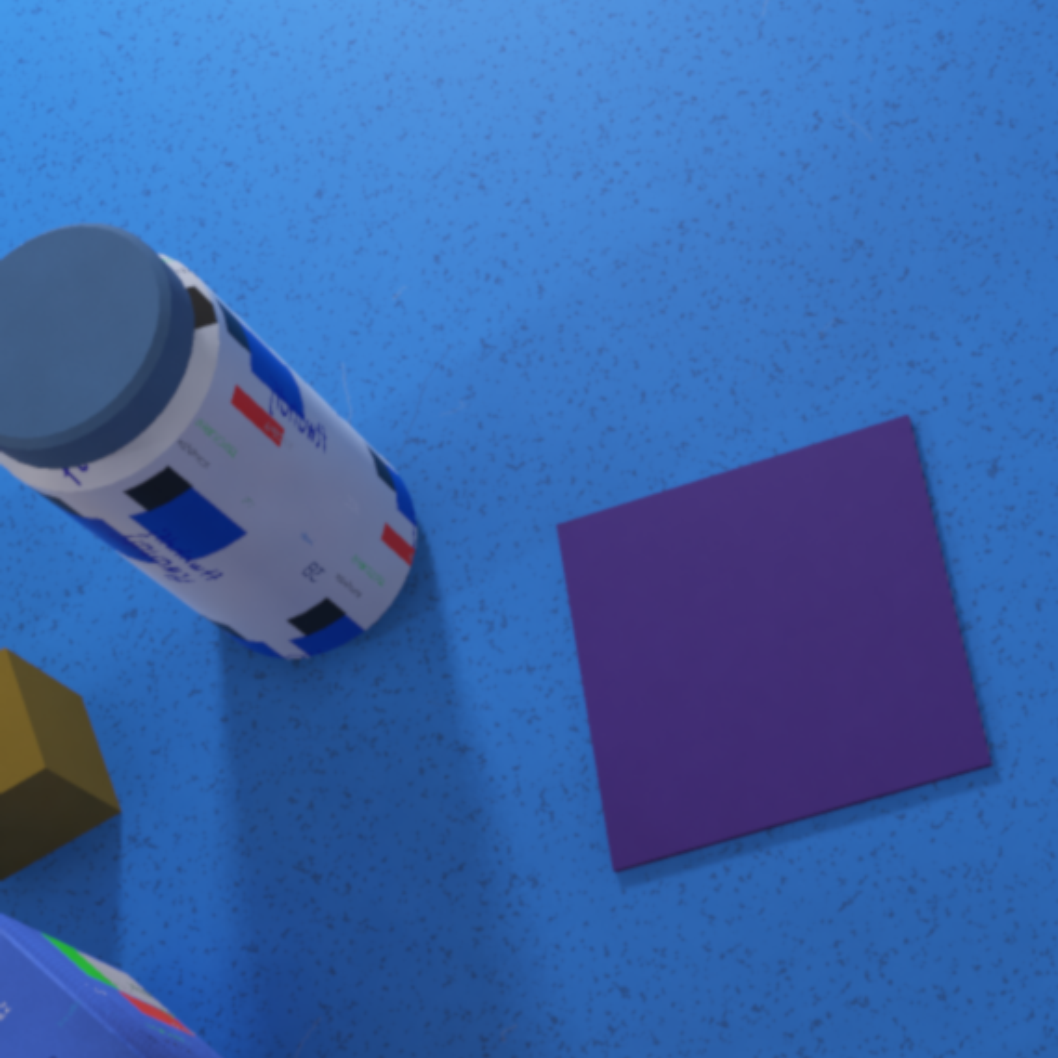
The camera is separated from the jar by 61.6 cm.
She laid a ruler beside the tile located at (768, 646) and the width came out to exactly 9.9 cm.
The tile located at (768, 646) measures 9.9 cm across.
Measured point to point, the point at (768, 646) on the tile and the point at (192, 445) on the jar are 15.5 cm apart.
